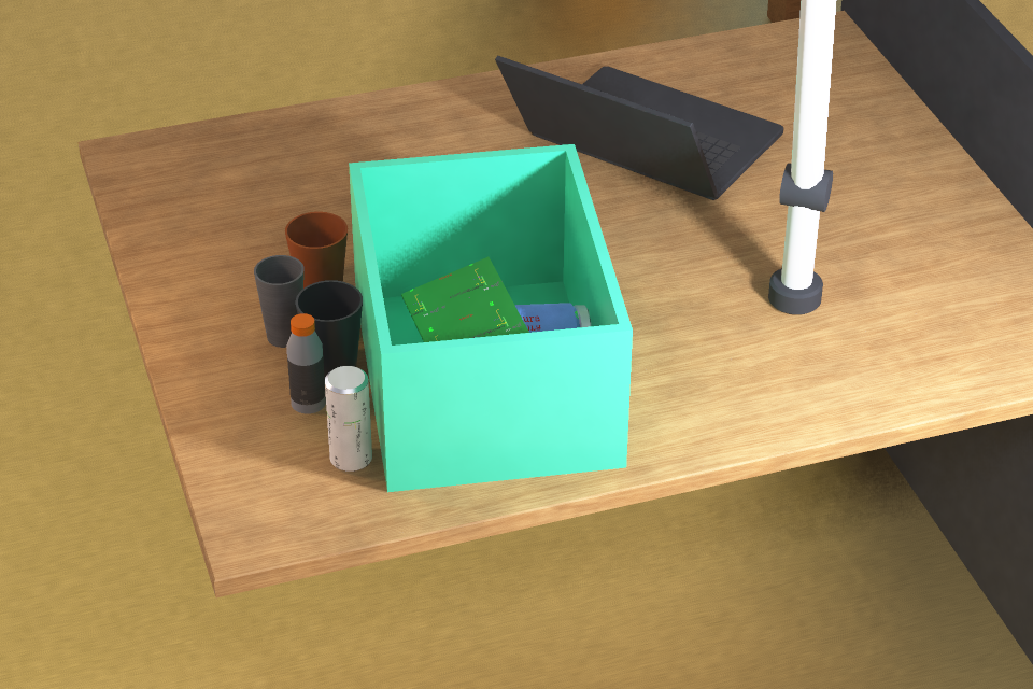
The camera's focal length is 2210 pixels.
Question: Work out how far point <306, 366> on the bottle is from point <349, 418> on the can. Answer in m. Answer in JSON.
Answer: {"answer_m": 0.13}

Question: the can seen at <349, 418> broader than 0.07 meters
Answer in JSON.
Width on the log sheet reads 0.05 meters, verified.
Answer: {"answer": false}

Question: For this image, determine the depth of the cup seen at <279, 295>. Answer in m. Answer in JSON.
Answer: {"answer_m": 2.81}

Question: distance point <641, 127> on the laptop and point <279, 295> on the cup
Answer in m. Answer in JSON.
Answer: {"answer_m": 0.58}

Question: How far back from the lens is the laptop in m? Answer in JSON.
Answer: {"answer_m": 3.04}

